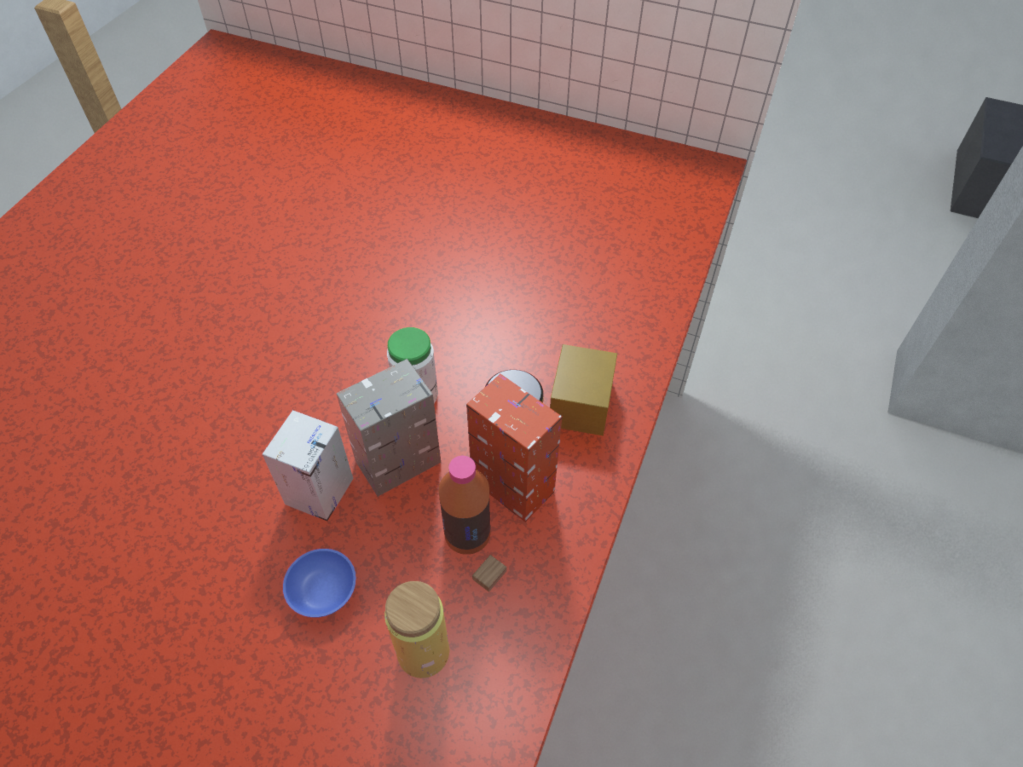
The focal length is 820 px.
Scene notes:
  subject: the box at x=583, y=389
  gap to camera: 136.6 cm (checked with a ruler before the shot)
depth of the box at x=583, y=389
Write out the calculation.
Depth = 136.6 cm (given)
No estimate is needed, so the answer is 136.6 cm.
